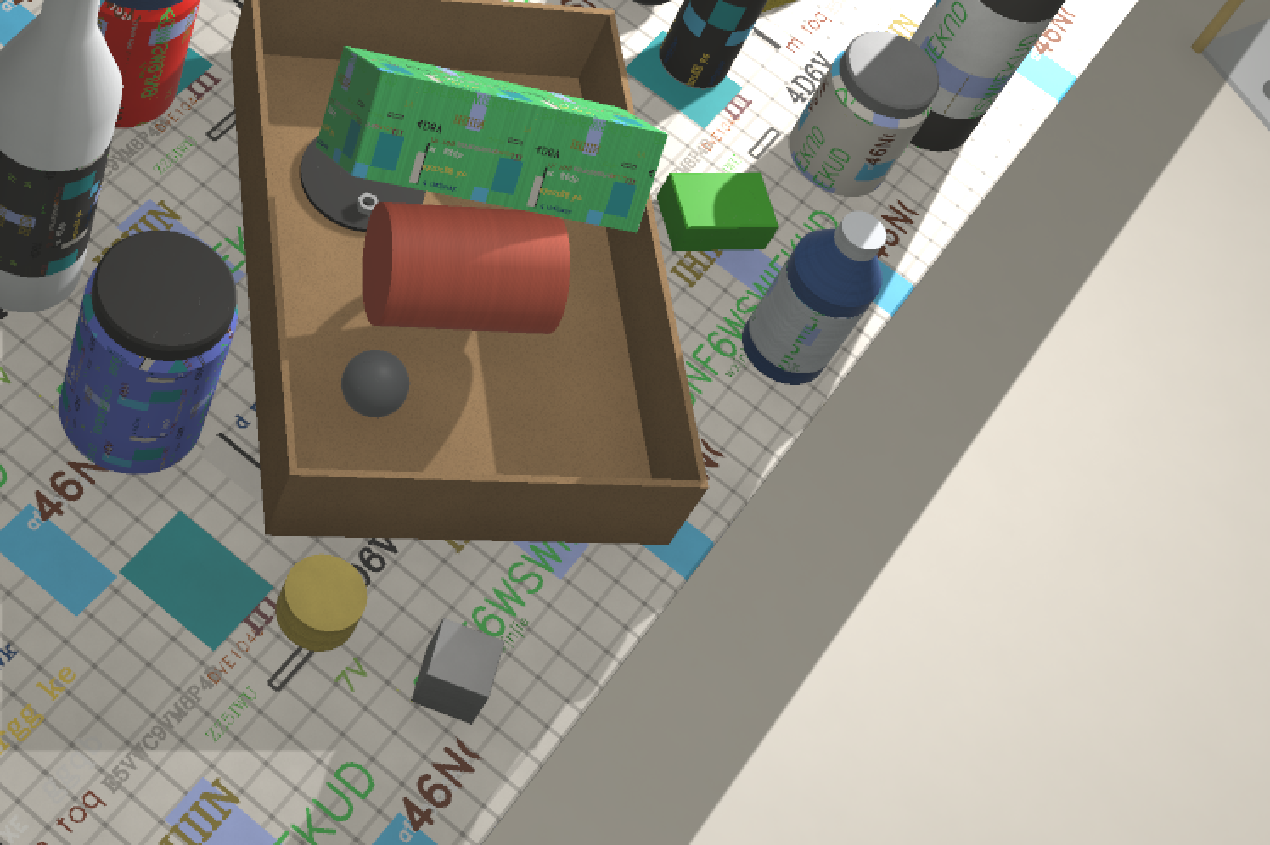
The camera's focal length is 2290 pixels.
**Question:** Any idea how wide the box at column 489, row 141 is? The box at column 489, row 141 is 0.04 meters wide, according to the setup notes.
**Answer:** 0.04 meters

